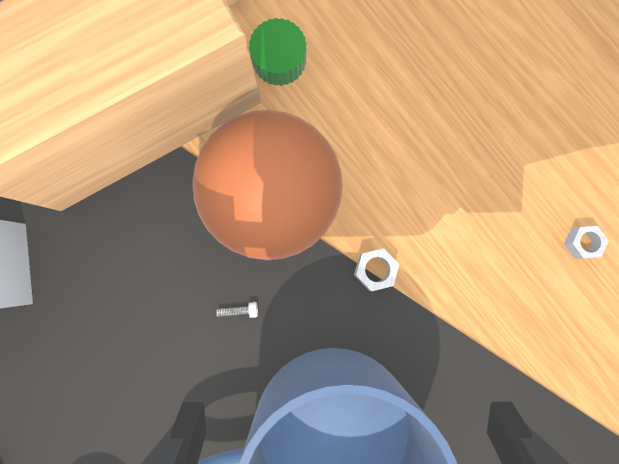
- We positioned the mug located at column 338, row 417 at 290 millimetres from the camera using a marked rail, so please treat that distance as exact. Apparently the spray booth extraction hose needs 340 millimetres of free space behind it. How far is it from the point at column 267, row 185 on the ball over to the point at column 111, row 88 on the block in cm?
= 8.1
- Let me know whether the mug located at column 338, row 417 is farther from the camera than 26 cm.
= yes
